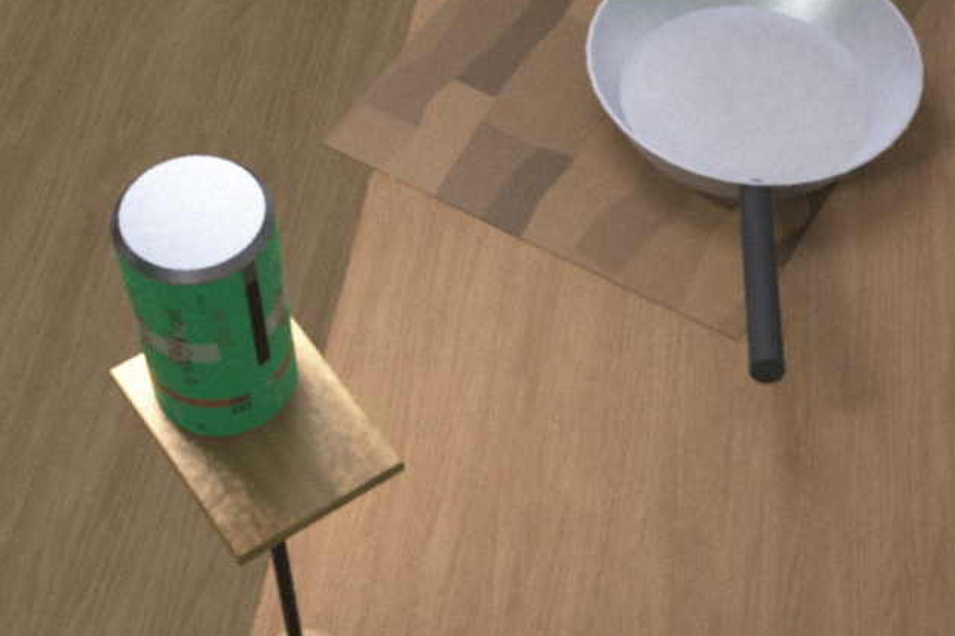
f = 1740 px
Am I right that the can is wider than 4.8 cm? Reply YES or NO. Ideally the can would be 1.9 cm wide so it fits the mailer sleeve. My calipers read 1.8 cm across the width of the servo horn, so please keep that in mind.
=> YES
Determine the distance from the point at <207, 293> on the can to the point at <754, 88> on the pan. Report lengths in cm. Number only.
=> 69.2
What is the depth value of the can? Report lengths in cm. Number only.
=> 68.4
